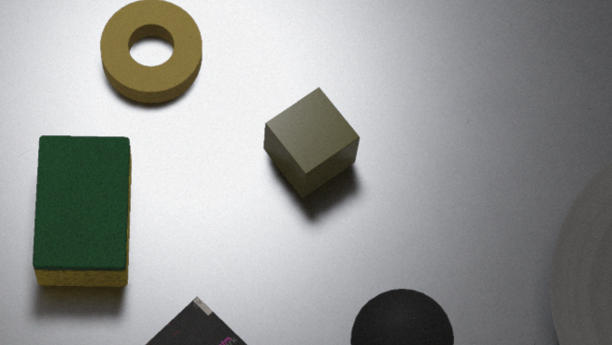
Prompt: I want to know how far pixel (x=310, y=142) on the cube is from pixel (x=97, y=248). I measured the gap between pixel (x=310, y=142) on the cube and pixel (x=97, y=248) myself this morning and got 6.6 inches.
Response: 6.6 inches.

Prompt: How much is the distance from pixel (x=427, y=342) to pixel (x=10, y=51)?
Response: Around 15.3 inches.

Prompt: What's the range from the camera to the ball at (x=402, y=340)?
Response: Around 48.9 inches.

